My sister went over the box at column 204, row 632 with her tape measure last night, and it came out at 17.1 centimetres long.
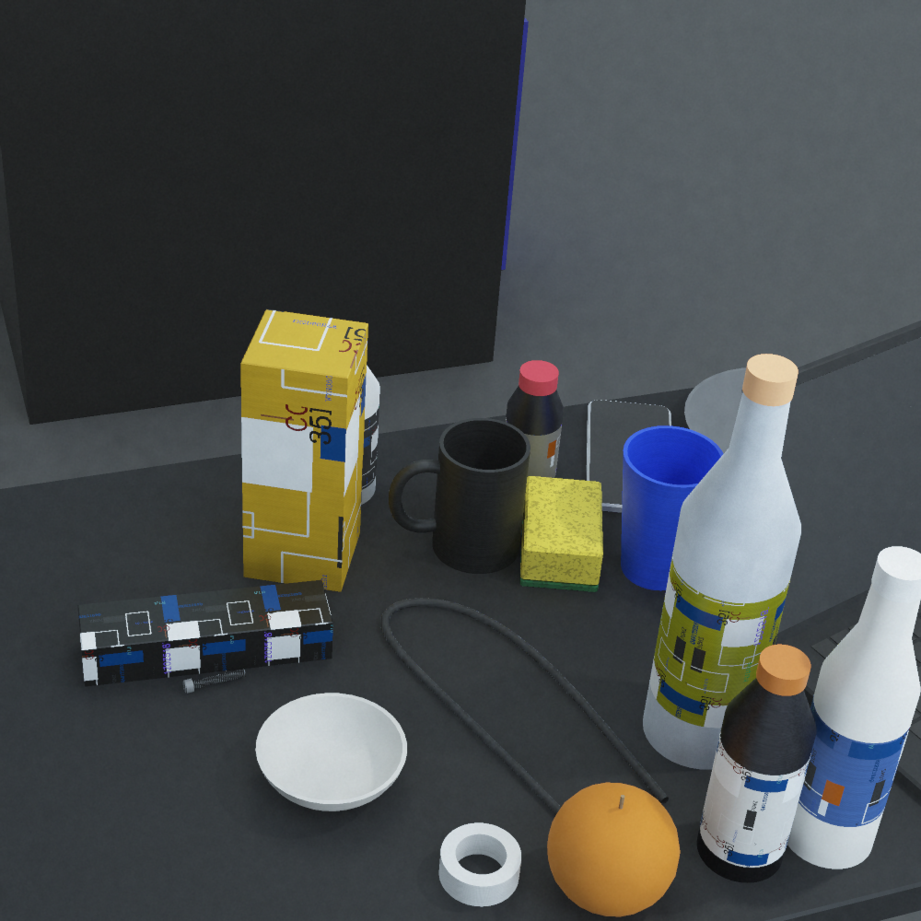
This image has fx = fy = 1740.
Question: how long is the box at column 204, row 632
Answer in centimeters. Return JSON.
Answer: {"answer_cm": 17.1}

